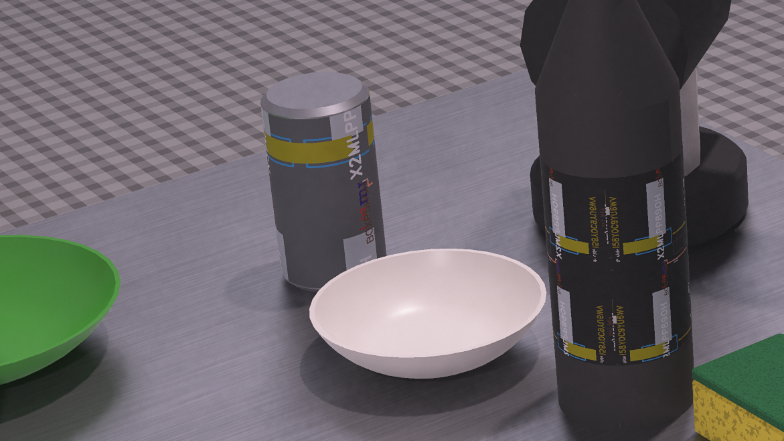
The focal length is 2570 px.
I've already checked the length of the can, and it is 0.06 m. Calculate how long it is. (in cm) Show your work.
Real span = 6.0 cm (given)
Answer: 6.0 cm
